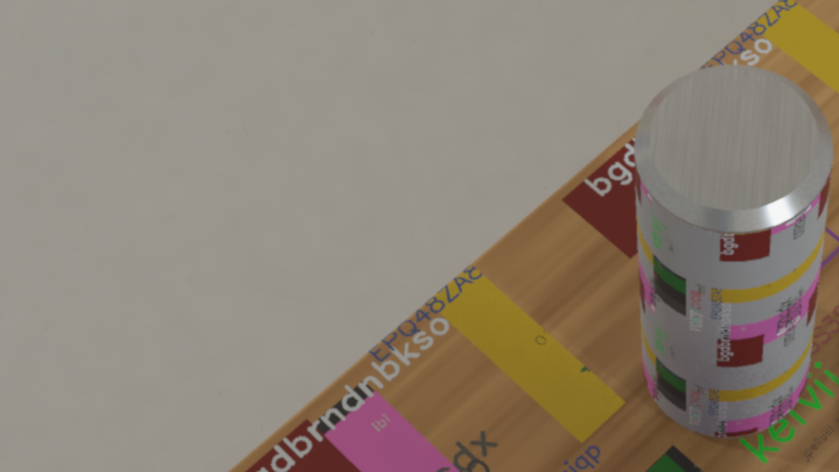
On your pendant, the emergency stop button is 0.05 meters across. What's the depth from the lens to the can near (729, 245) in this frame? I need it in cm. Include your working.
Actual size: about 5.1 cm
Opposite edges: (638, 251), (822, 251)
Size in pixels = 822 - 638 = 184 px
Focal length: about 1990 px
Depth = focal length * actual size / size in pixels = 1990 * 5.1 / 184 = 55.2 cm
